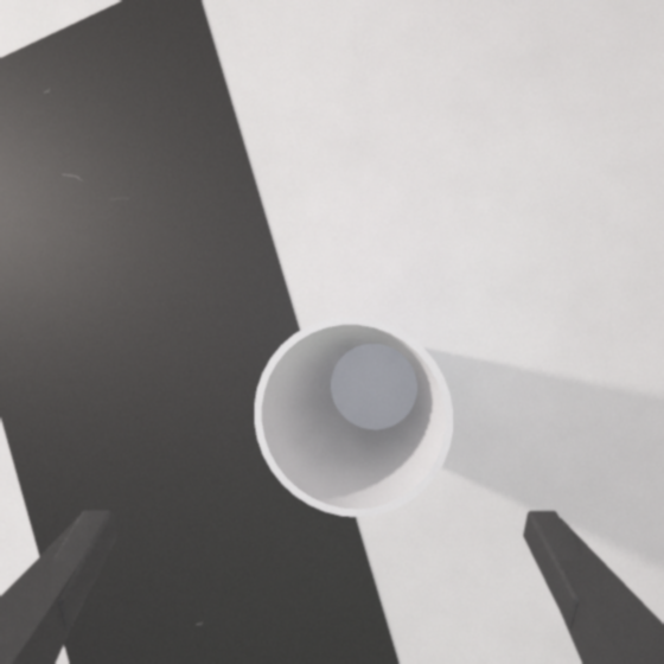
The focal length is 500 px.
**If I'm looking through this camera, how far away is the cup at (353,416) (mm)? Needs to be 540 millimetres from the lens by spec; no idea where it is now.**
That's 295 millimeters.

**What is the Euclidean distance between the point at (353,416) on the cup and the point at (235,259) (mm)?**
That's roughly 120 millimeters.

